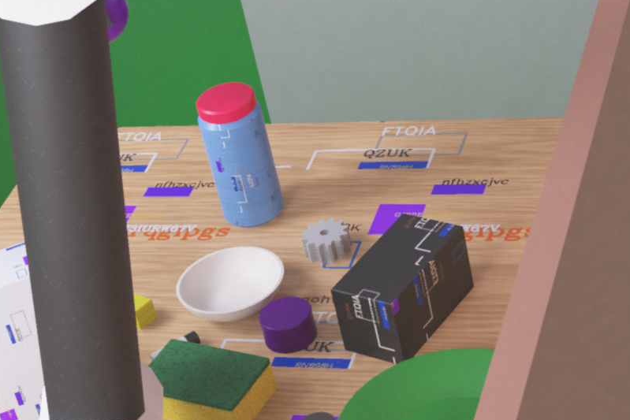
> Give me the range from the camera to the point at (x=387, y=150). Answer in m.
Estimated at 1.95 metres.
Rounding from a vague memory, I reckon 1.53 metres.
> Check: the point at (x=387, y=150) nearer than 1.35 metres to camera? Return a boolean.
false
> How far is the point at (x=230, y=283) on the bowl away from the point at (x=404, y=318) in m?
Around 0.24 metres.
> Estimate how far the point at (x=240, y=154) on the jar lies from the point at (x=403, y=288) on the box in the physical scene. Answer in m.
approx 0.29 metres
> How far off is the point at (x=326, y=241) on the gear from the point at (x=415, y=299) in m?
About 0.18 metres, straight-line.
